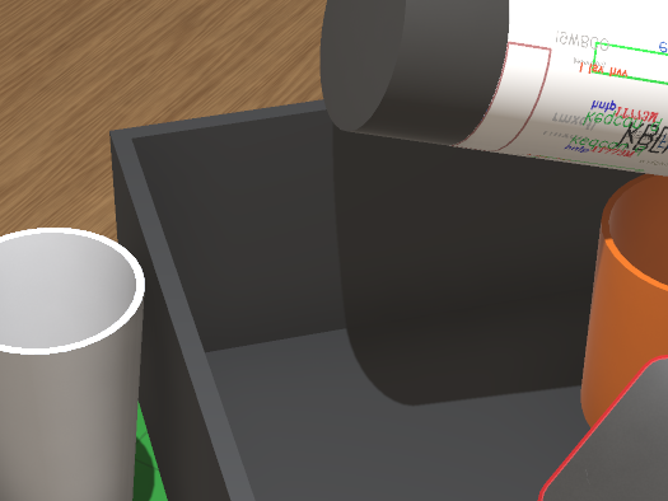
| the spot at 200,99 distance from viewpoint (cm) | 262.1 |
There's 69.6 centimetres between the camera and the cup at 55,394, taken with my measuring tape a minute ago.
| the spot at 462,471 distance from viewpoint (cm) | 79.7 |
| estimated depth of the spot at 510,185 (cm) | 84.2 |
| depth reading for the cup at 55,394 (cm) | 69.6 |
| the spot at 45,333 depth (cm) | 75.9 |
